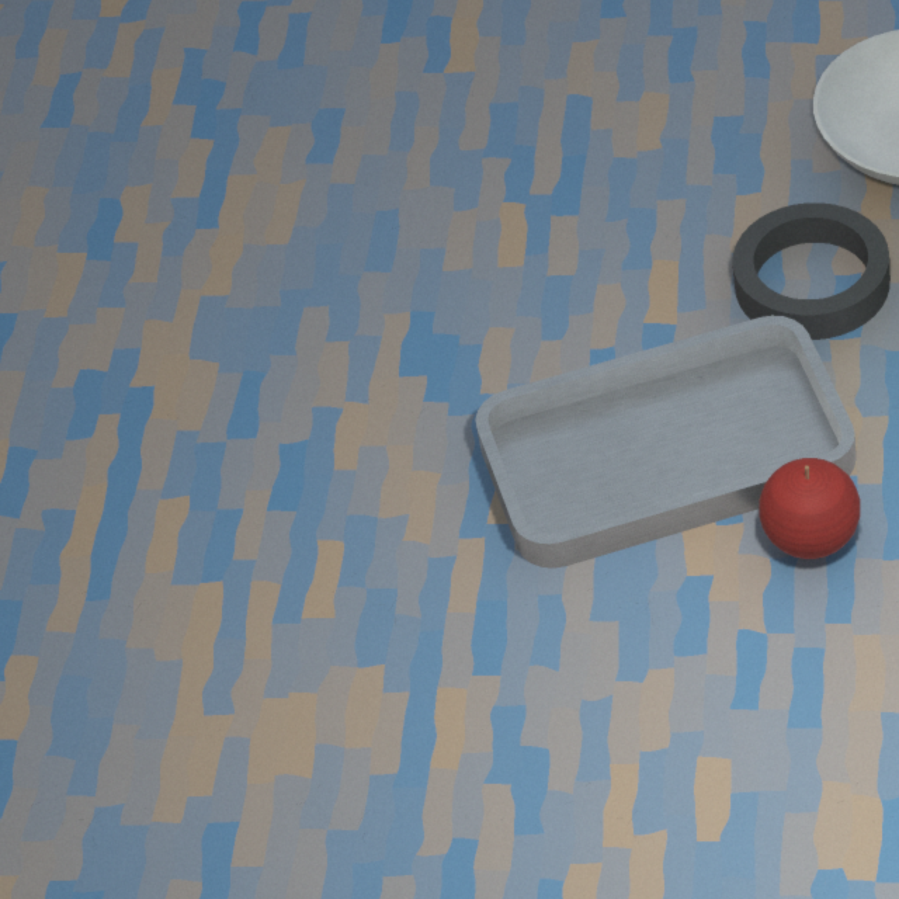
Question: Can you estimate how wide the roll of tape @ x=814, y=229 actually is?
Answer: 10 cm

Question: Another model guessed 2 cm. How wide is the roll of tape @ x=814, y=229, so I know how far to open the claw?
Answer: 10 cm

